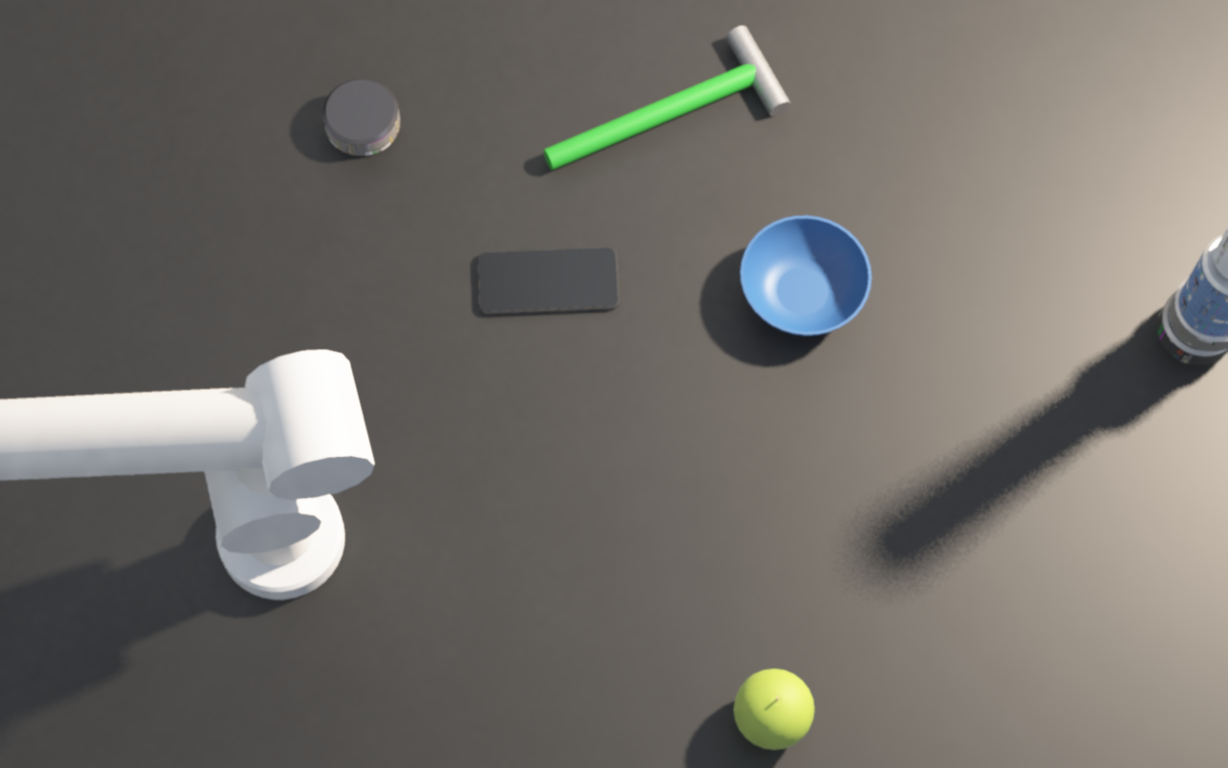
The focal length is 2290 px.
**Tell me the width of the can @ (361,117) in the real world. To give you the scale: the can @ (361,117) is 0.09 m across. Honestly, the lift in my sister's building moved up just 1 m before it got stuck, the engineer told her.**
0.09 m.

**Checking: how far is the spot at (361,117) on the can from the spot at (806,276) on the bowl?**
0.56 m.

